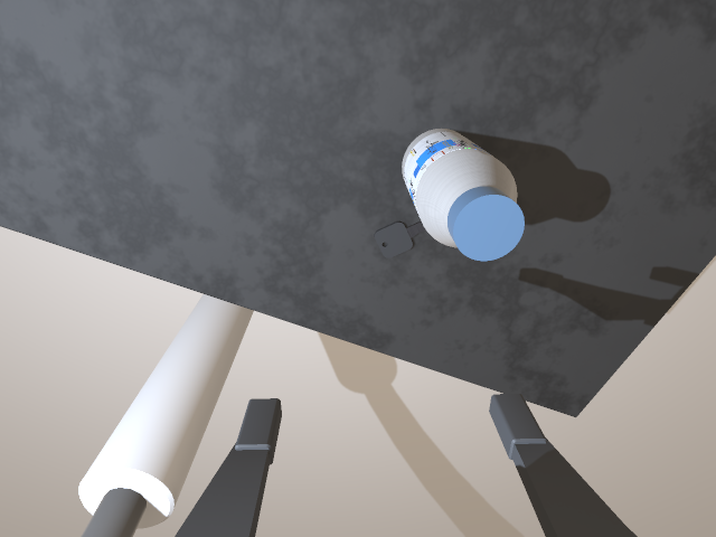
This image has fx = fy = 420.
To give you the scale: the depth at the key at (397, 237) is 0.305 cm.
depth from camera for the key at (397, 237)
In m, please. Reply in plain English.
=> It looks closer to 0.305 m, so I'd double-check that 0.305 cm.
